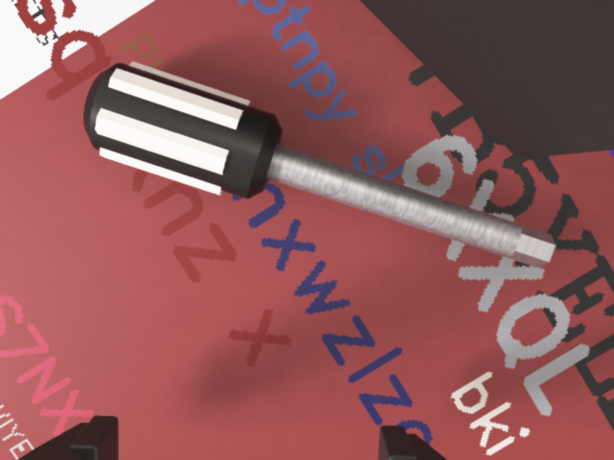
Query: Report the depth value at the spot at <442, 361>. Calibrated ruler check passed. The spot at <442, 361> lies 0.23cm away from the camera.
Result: Roughly 15.8cm. The 0.23cm figure must have the wrong number or unit.
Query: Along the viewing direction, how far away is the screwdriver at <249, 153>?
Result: 12.8cm.
